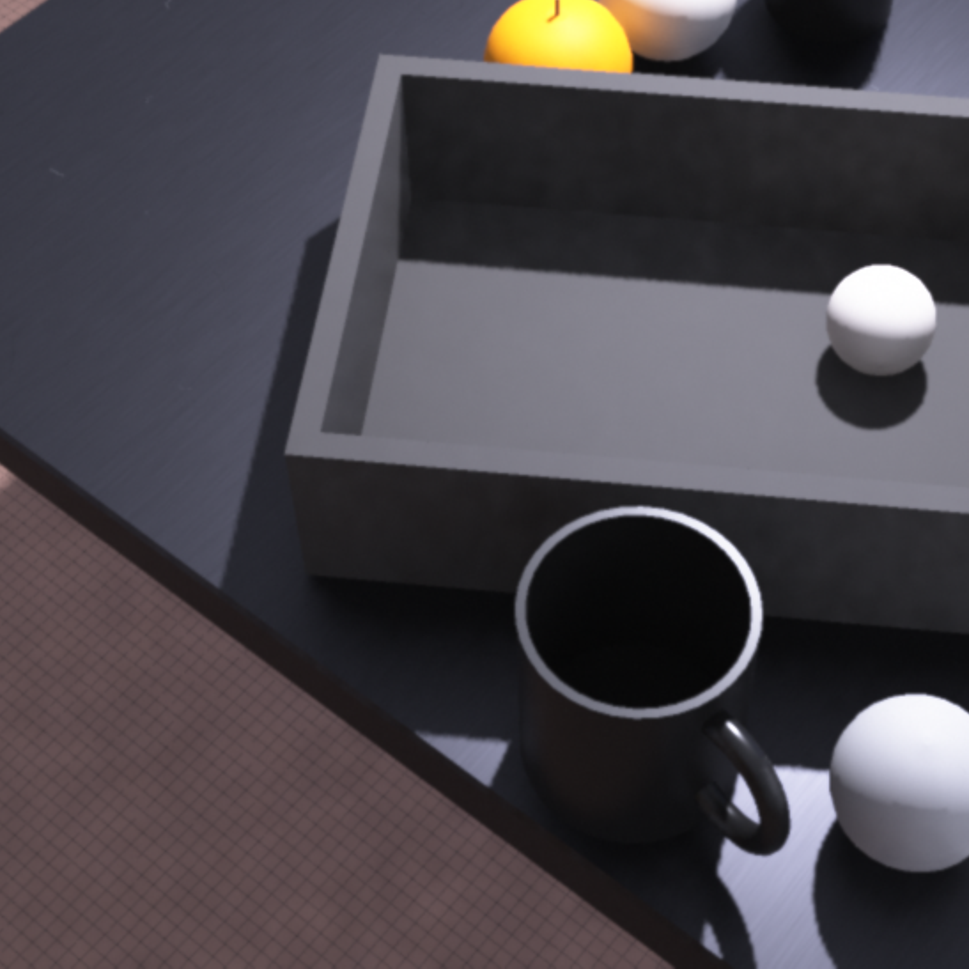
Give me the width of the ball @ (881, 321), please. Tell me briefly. Something like 4.1 centimetres.
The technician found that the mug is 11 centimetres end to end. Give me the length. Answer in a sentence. The stated value is 11 centimetres.
